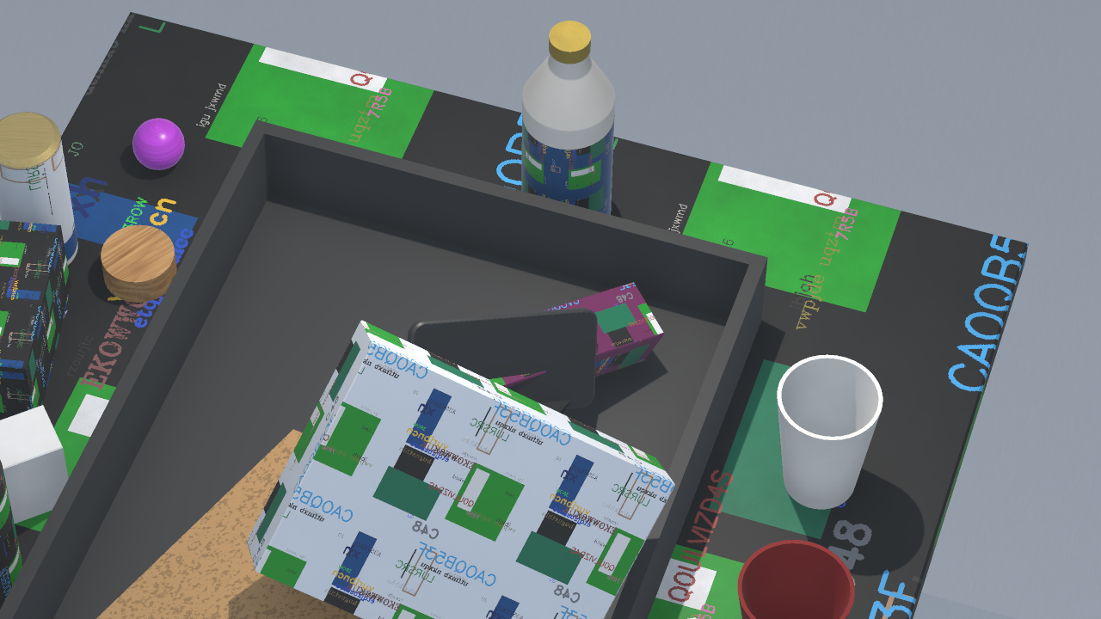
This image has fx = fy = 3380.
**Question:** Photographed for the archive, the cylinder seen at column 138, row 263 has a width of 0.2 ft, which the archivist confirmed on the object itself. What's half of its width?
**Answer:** 0.1 ft.

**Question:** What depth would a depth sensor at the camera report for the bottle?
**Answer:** ~9.1 ft.

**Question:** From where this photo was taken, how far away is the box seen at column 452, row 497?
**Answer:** ~8.2 ft.

